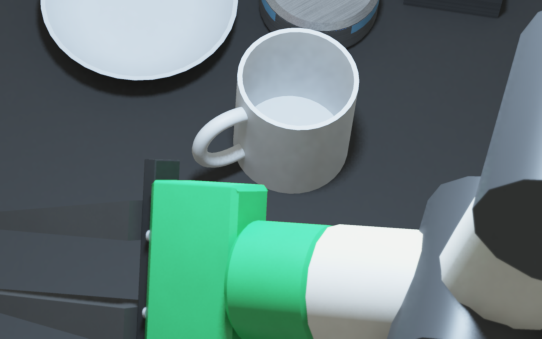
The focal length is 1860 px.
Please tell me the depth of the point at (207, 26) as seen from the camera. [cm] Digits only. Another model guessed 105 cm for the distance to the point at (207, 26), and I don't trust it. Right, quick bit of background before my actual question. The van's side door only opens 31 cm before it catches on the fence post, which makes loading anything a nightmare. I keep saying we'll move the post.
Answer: 131
